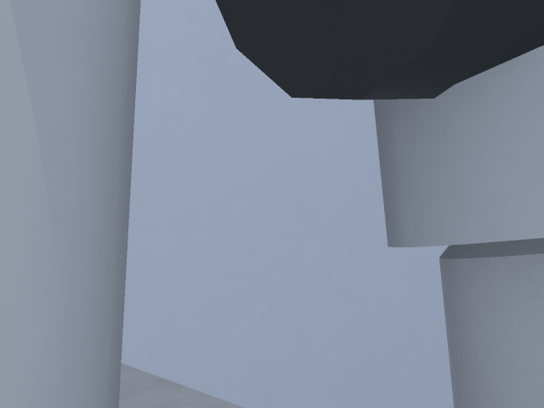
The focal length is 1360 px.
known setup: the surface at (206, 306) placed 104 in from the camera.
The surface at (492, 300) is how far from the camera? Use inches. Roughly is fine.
Approx. 9 in.
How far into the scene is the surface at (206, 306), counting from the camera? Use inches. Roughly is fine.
104 in.
